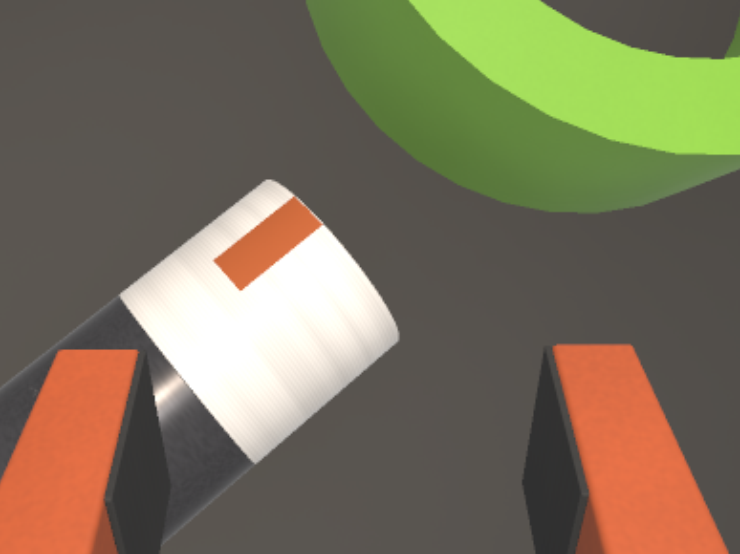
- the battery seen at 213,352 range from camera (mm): 129
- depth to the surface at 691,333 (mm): 176
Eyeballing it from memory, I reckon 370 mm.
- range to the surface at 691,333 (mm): 176
